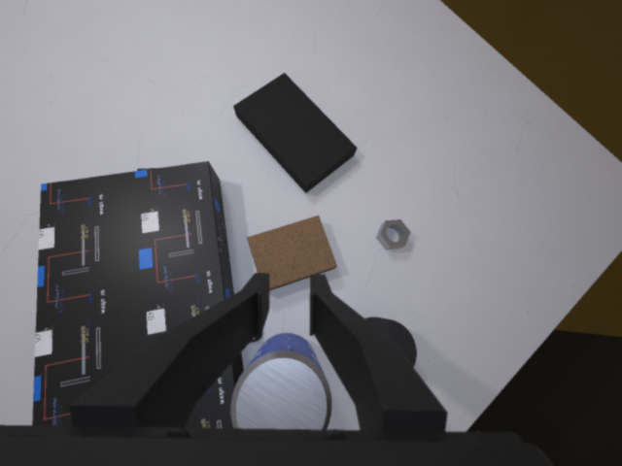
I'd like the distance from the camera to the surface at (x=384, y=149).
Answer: Roughly 14.5 inches from the viewpoint.
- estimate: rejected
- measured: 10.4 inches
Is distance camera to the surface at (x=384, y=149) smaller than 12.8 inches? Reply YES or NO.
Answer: YES
